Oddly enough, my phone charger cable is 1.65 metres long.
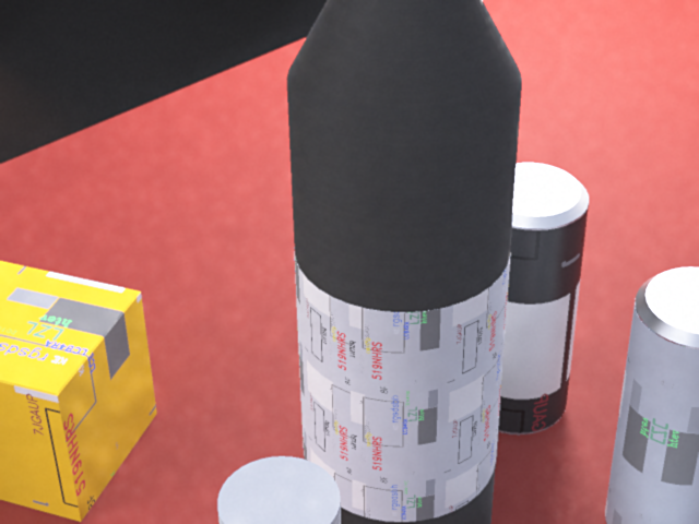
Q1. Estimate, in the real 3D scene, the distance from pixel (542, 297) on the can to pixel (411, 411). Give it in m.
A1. 0.113 metres.

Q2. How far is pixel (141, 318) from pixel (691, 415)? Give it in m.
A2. 0.266 metres.

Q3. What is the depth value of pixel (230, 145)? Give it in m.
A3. 0.91 metres.

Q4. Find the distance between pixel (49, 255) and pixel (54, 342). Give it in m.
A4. 0.204 metres.

